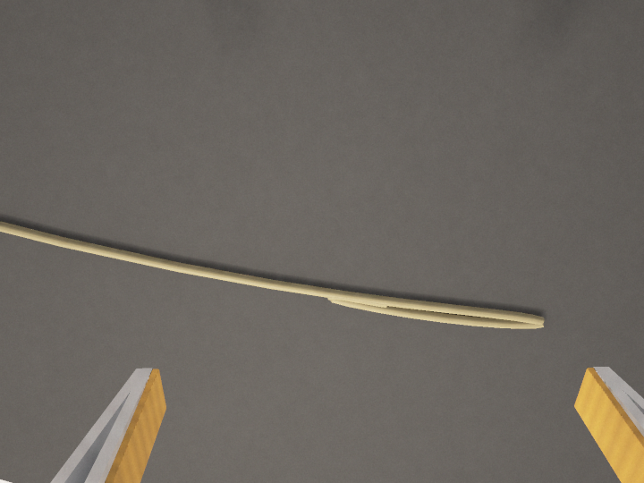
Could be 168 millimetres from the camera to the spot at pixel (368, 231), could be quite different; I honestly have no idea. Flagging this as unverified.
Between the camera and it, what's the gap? It's 160 millimetres away.
